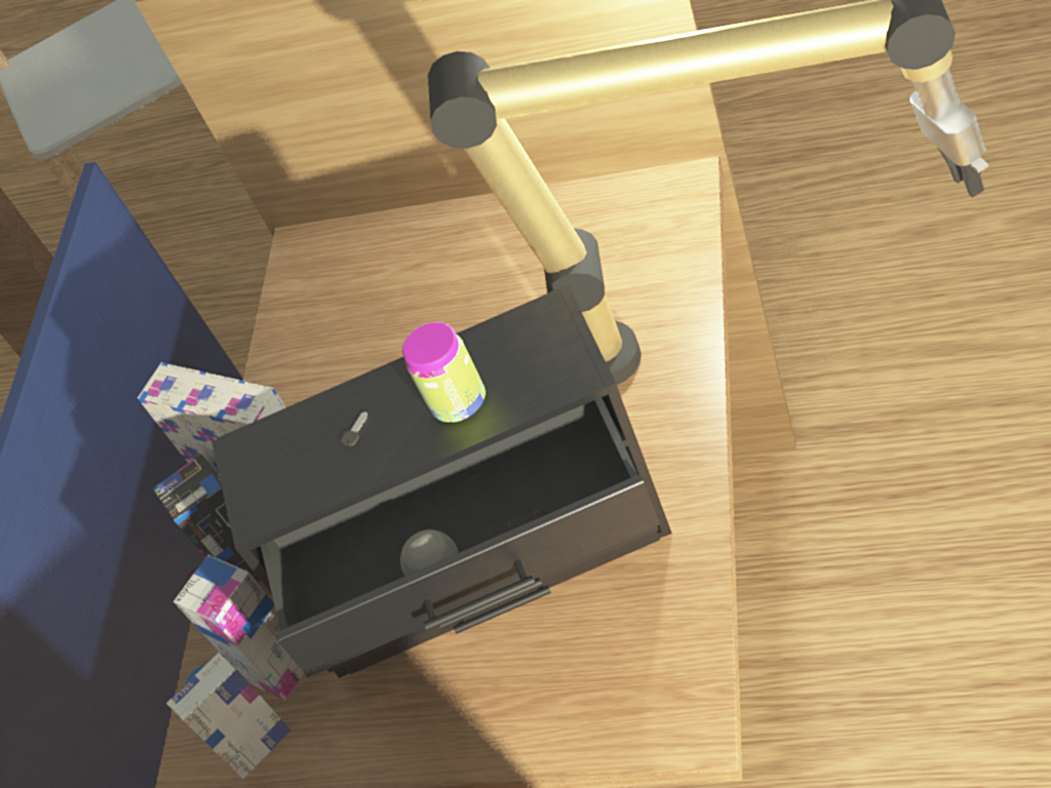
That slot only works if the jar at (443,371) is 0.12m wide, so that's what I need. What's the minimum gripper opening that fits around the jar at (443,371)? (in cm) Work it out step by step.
Distance: about 168.7 cm
Edges: (416, 385), (470, 358)
Size in pixels = sqrt((470 - 416)^2 + (385 - 358)^2) = 60 px
Focal length: about 1520 px
Actual size = distance * size in pixels / focal length = 168.7 * 60 / 1520 = 6.7 cm
